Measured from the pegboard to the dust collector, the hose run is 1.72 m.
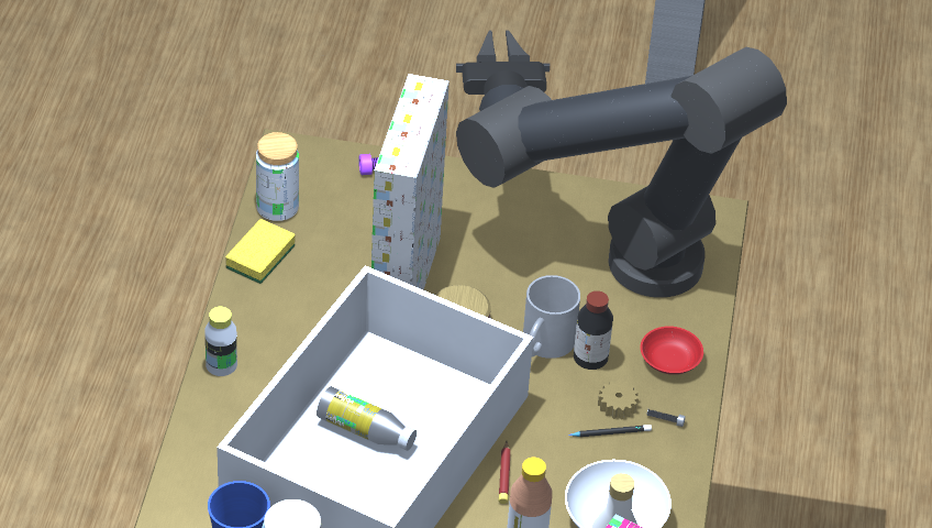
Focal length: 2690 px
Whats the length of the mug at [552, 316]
0.11 m
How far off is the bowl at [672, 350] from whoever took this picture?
3.75 m
